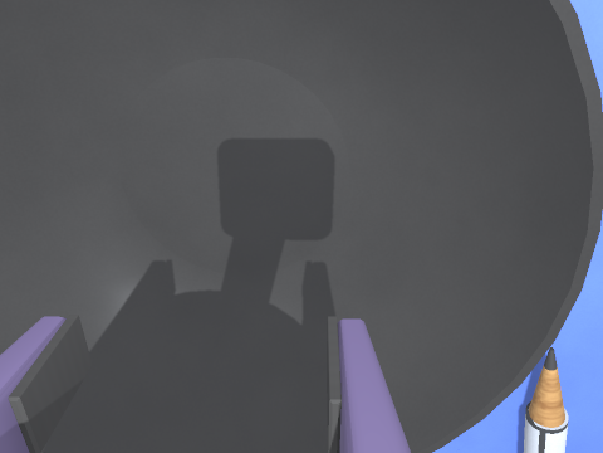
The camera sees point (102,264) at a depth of 18 cm.
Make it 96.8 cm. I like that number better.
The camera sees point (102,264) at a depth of 18 cm.
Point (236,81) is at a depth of 15.3 cm.
